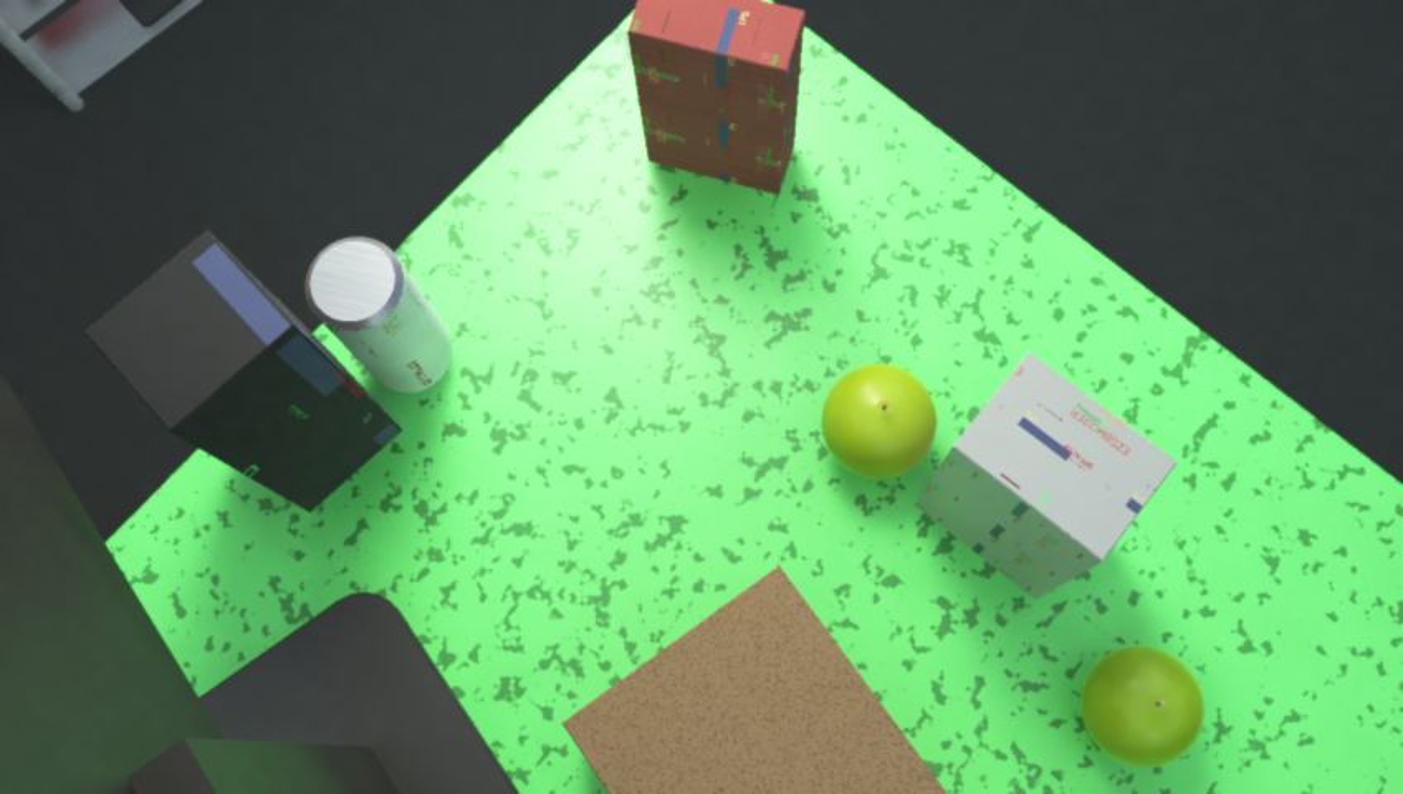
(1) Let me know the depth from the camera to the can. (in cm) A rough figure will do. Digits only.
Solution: 72
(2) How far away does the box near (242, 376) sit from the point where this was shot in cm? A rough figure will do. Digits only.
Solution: 64
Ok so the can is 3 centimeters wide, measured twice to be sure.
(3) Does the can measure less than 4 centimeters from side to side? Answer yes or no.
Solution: yes
